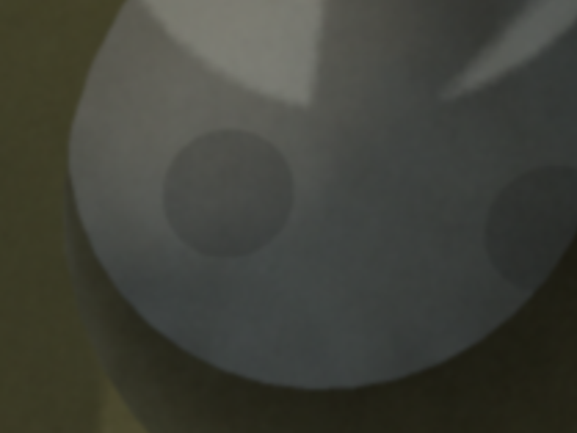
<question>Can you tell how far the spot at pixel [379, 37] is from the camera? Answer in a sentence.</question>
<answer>I'd estimate 17 cm.</answer>
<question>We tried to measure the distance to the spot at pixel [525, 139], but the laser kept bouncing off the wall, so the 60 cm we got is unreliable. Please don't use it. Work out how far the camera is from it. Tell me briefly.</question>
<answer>17.7 cm or so.</answer>
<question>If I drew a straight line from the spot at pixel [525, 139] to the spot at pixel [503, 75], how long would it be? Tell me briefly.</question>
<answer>About 1 cm, straight-line.</answer>
